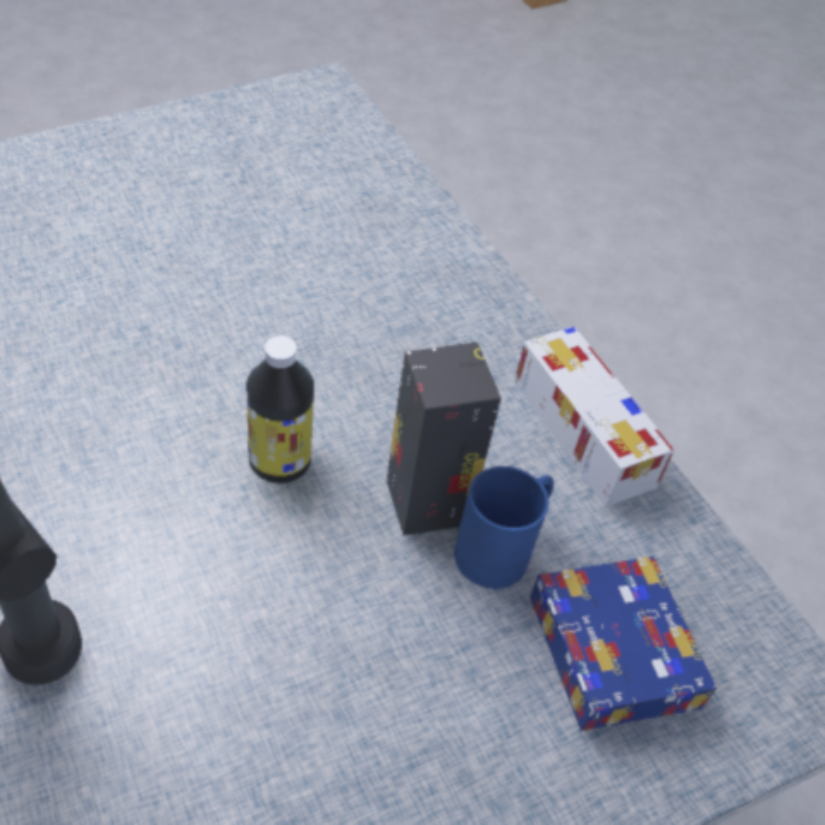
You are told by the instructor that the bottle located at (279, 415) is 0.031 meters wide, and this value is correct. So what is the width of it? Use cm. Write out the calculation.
Actual size = 3.1 cm (given)
Answer: 3.1 cm
